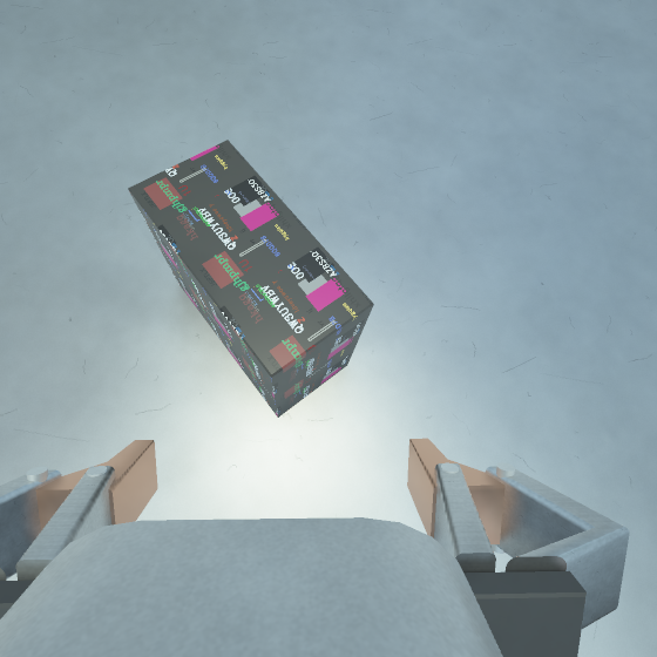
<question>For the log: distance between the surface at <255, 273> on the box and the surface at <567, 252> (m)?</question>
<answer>Roughly 0.258 m.</answer>
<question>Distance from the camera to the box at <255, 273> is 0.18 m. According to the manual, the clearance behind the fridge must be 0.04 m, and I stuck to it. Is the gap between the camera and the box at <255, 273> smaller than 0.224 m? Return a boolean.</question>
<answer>True</answer>
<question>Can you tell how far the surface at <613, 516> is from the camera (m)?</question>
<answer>Roughly 0.245 m.</answer>
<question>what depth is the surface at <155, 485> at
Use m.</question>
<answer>Roughly 0.131 m.</answer>
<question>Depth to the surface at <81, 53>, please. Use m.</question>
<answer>Roughly 0.353 m.</answer>
